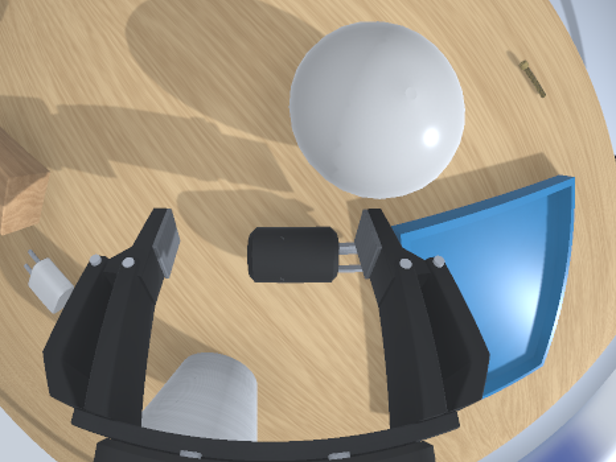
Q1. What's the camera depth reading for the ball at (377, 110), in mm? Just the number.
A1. 77

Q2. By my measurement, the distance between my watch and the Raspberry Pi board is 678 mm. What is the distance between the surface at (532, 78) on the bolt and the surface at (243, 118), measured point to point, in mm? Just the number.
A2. 201

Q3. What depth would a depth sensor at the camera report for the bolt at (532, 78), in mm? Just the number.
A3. 136

